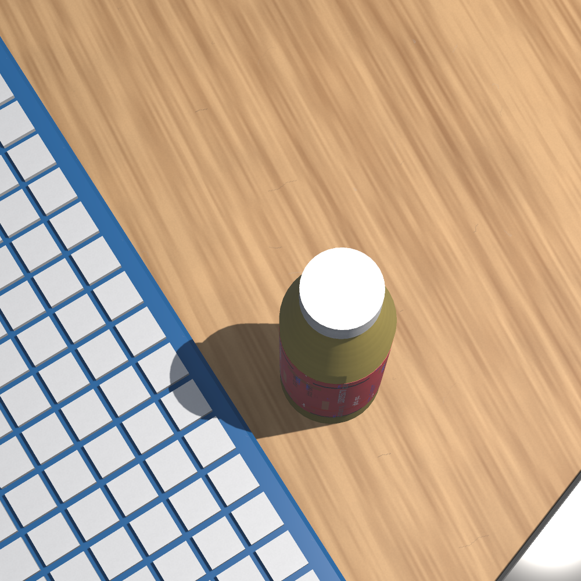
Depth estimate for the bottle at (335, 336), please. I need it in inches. 20.3 in
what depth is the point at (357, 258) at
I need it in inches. 20.2 in
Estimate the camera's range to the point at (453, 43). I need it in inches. 27 in
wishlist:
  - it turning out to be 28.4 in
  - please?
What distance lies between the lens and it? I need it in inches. 27 in
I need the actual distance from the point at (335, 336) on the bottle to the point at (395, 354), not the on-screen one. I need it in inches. 5.2 in
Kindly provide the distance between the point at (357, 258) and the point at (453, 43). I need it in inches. 8.2 in
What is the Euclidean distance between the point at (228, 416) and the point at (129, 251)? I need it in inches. 3.4 in
